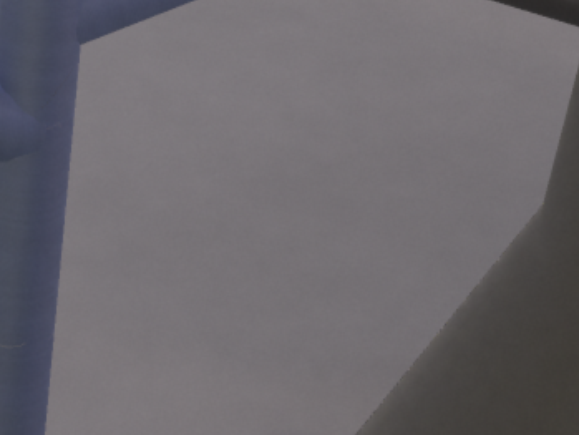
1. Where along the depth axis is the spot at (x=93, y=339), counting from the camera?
615mm
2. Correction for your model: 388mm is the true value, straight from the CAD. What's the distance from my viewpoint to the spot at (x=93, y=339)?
388mm
